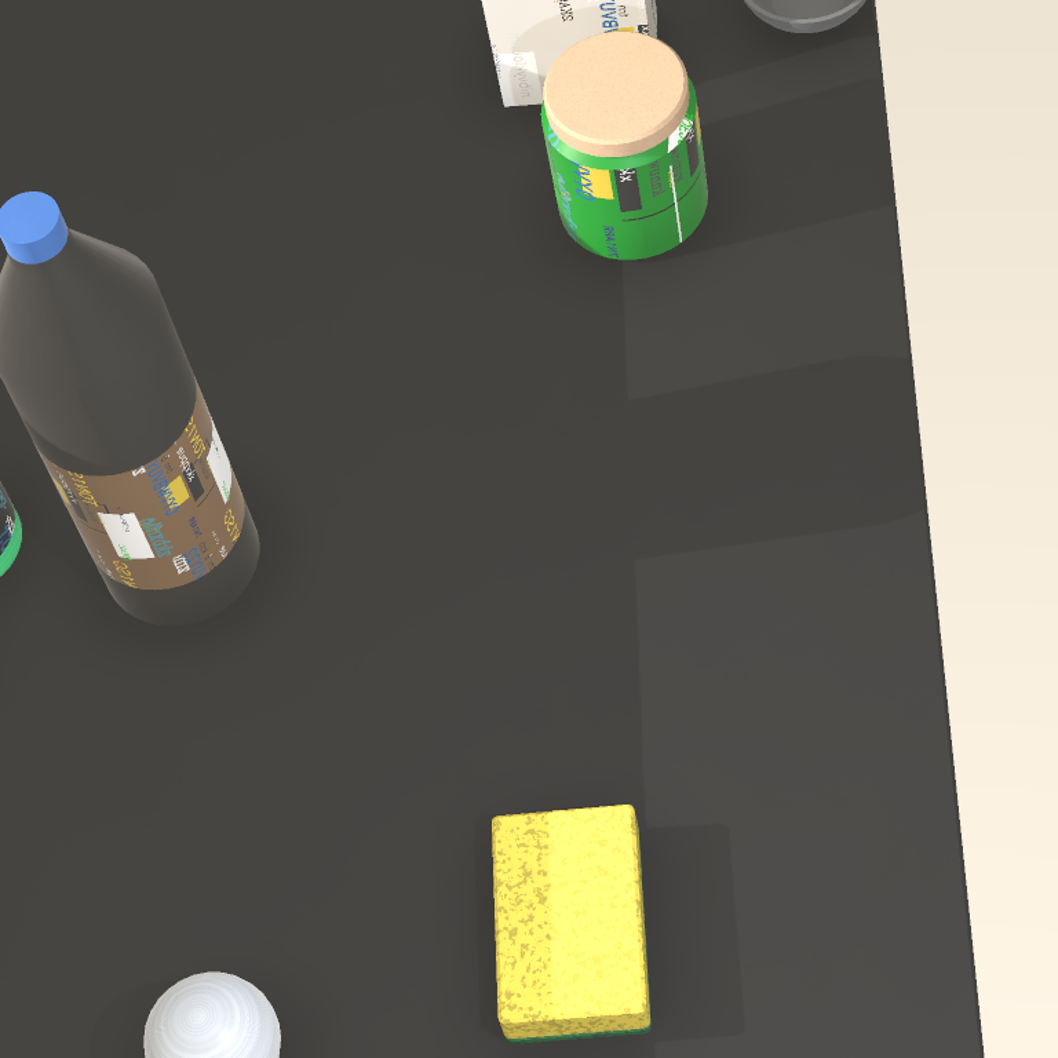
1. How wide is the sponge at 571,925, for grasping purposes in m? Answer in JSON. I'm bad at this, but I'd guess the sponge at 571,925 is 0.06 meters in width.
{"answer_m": 0.07}
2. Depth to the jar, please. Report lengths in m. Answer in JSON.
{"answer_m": 1.58}
